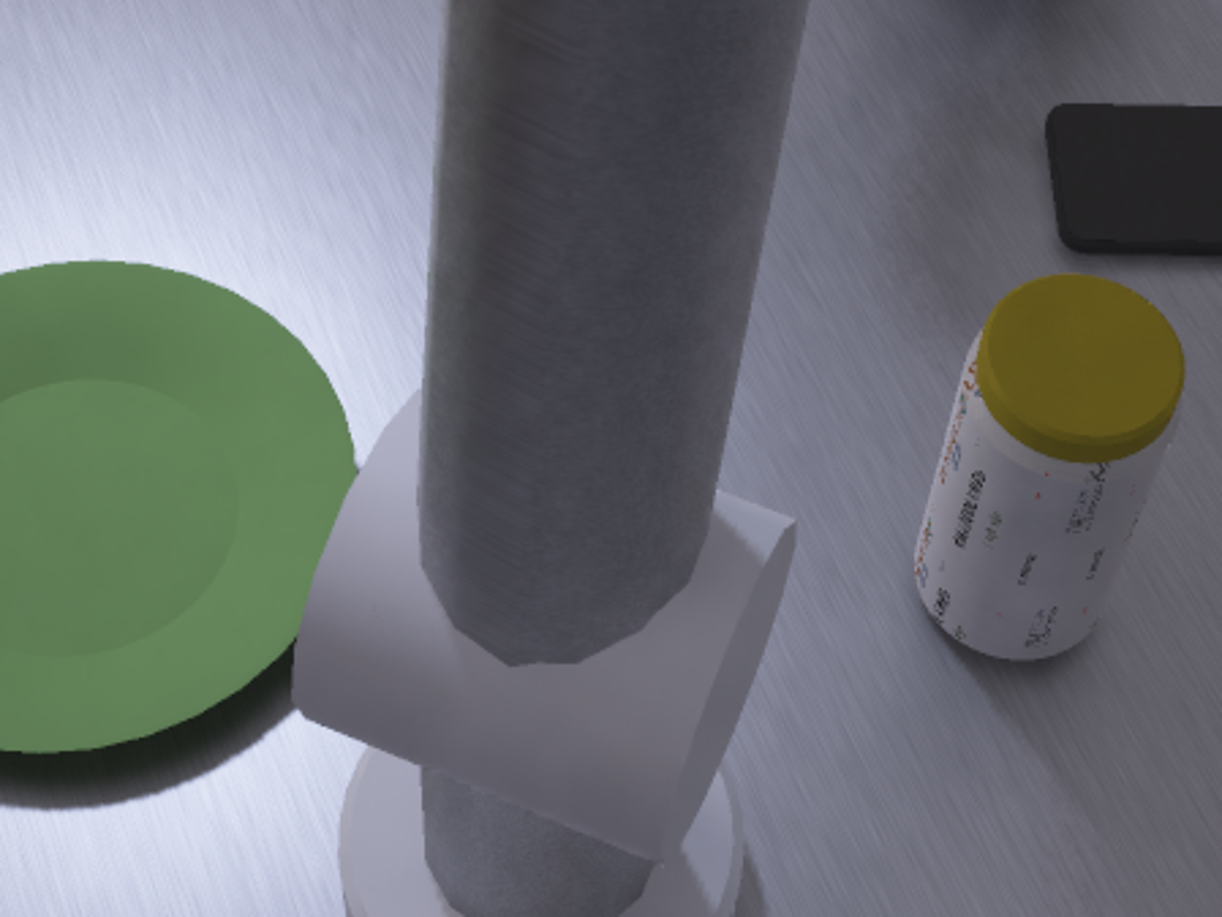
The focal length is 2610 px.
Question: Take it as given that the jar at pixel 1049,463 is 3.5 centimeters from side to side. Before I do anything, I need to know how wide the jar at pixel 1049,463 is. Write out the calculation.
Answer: True span = 3.5 cm (your figure)
There's nothing to calculate: the width is 3.5 cm.
